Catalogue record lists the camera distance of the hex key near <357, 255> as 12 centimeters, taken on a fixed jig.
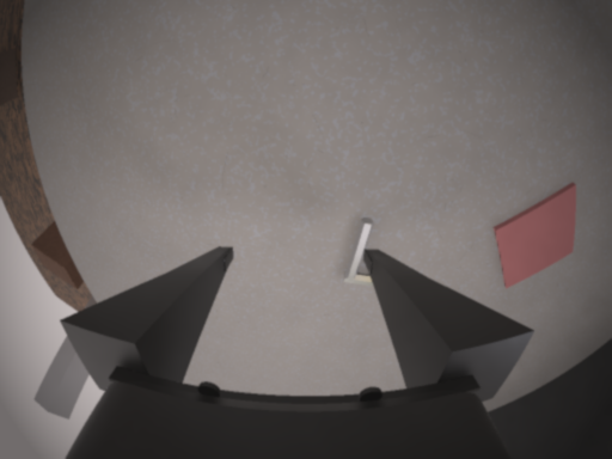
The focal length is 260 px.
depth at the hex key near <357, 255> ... 12 centimeters
